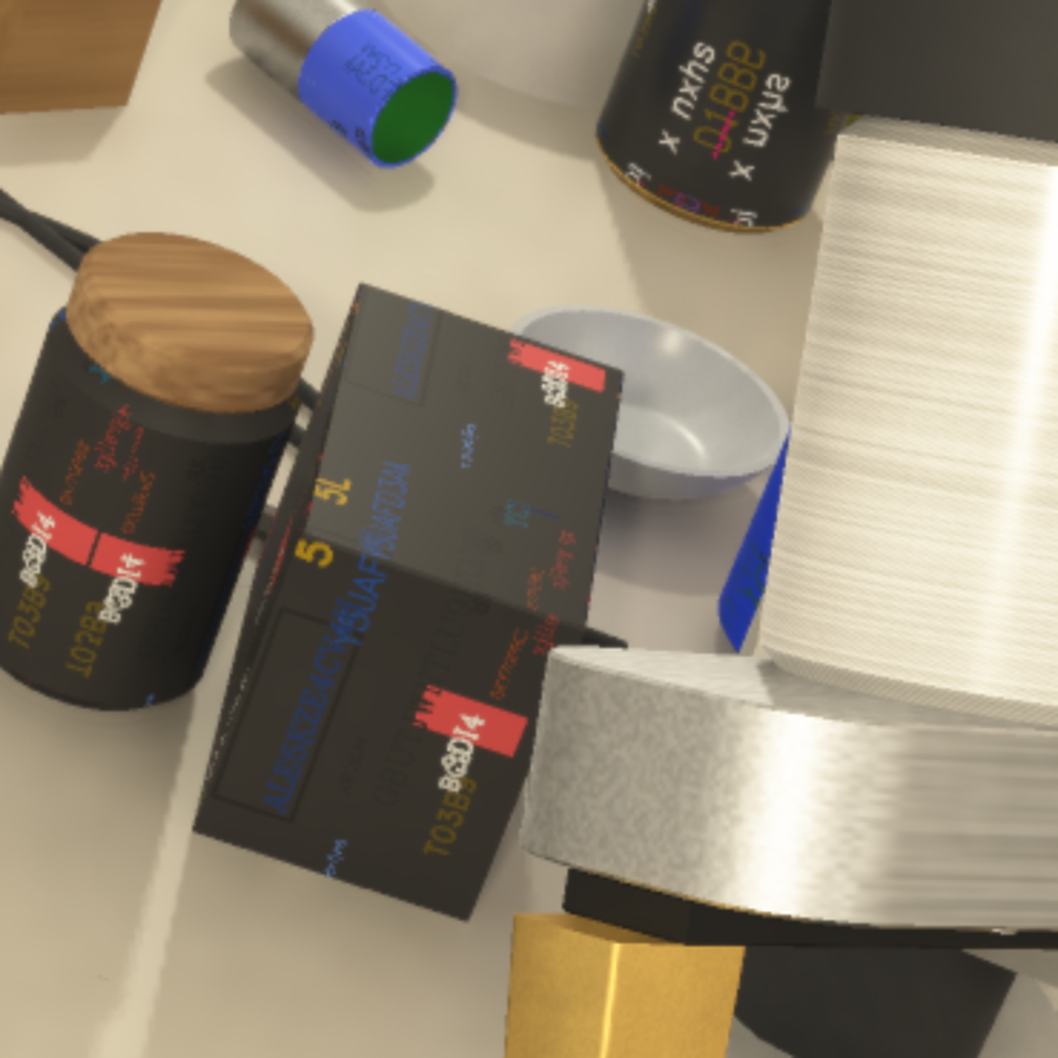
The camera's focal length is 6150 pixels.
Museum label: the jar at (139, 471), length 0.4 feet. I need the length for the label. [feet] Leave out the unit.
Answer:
0.4
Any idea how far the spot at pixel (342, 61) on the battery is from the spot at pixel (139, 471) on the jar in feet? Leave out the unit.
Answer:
1.2
